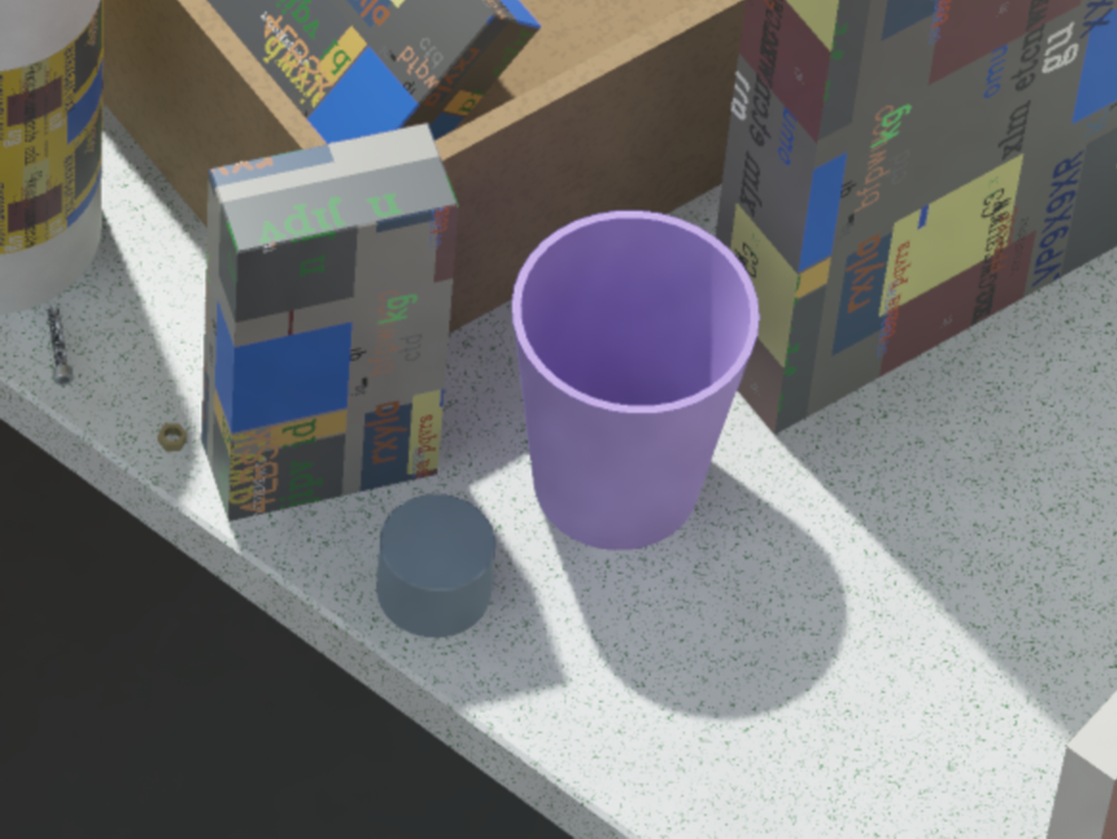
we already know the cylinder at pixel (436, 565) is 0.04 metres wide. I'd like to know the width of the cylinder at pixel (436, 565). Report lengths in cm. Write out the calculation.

Actual size ~ 4.0 cm (as stated)
There's nothing to calculate: the width is 4.0 cm.
